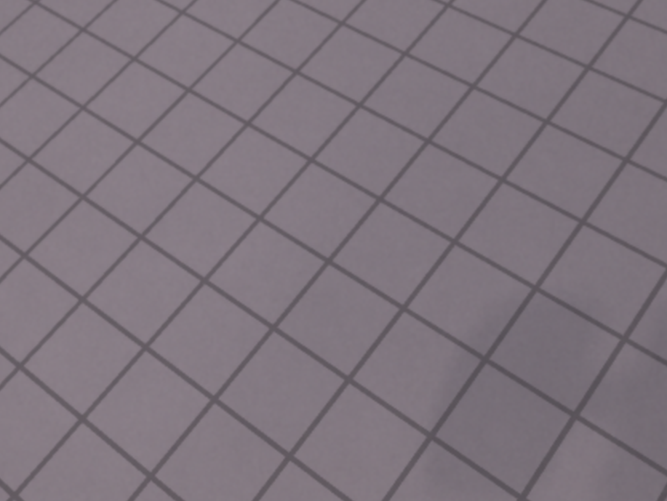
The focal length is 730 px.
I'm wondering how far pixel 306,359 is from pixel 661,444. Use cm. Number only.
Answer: 9.2
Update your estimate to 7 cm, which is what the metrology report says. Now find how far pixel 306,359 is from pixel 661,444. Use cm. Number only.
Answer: 7
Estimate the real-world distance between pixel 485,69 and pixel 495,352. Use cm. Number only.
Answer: 7.6
